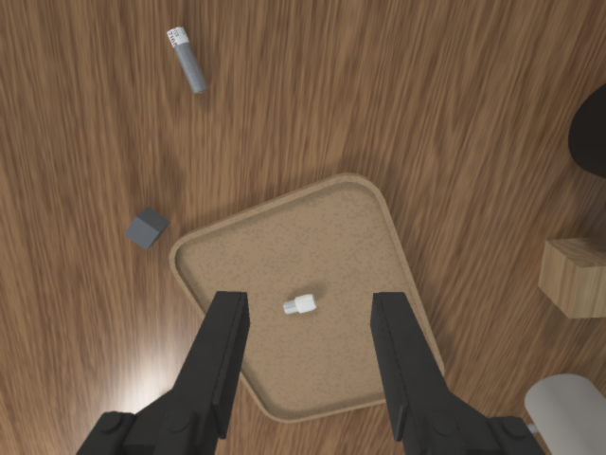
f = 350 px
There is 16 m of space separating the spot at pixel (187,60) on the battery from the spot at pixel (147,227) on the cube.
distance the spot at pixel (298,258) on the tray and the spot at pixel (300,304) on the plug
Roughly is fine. 5 cm
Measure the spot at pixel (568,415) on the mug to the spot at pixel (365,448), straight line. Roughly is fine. 25 cm
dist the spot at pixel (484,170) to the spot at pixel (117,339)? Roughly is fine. 46 cm
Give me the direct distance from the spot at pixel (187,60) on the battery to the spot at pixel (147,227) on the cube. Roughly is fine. About 16 cm, going by the photo. Is 16 m a typo?
